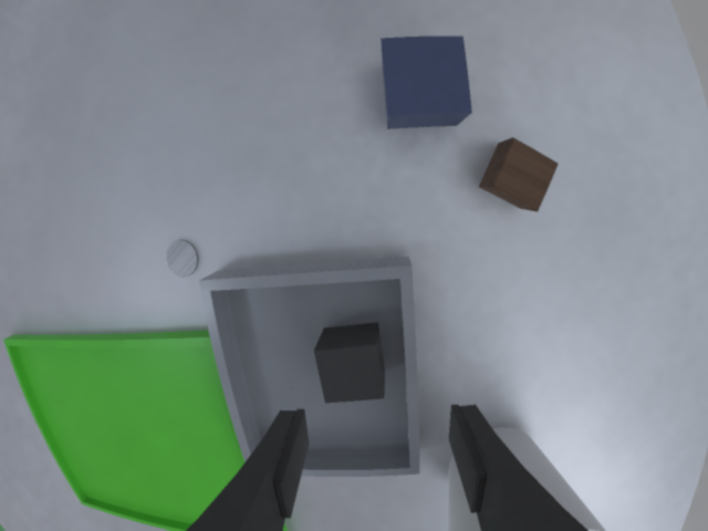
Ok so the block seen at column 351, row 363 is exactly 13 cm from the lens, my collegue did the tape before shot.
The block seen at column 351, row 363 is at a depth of 13 cm.
